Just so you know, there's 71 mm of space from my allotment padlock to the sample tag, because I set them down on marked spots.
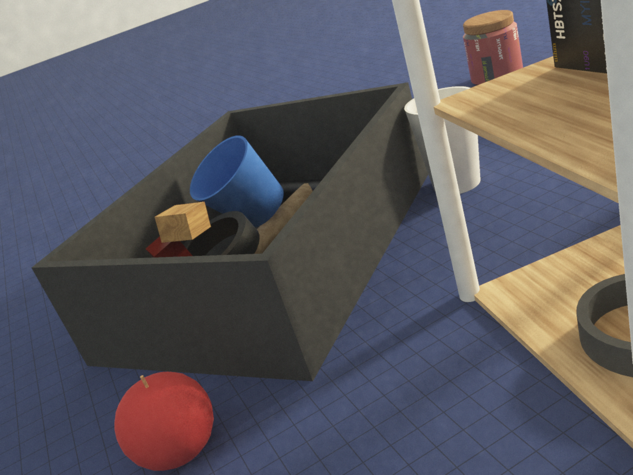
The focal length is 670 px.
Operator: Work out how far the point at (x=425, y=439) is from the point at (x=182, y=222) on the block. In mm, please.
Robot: 315 mm
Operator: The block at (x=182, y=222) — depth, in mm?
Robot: 645 mm
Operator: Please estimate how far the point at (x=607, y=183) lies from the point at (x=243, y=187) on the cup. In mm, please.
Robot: 462 mm
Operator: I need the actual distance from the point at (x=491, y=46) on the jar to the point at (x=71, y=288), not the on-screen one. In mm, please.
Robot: 719 mm
